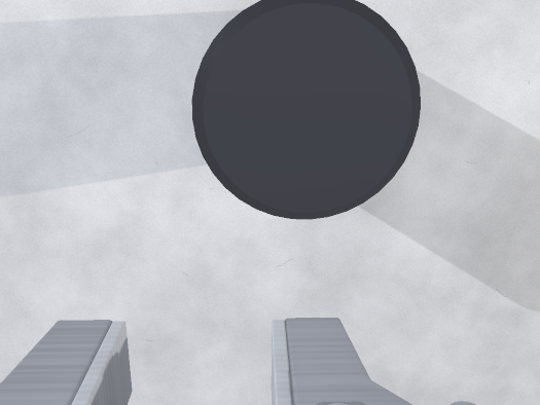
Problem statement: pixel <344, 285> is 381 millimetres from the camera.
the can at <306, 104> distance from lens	198 millimetres.
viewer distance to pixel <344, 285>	381 millimetres.
